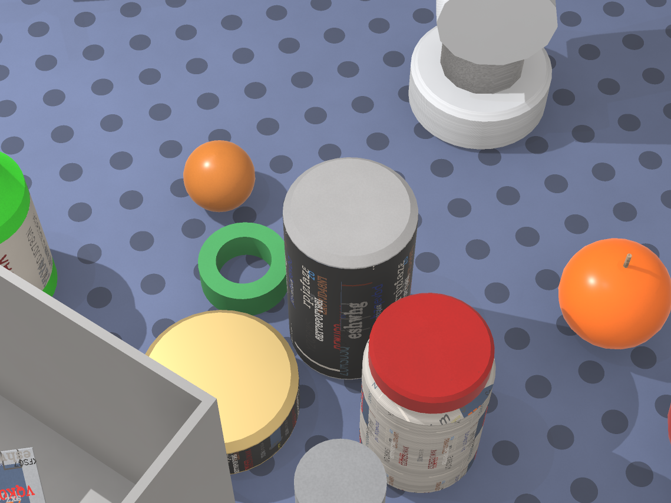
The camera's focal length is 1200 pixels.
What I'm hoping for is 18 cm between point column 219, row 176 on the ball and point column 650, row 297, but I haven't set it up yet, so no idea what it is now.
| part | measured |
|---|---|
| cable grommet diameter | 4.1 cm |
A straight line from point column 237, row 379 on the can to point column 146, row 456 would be 7.2 cm long.
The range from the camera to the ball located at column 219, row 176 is 69.5 cm.
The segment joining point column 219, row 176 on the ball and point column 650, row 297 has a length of 25.1 cm.
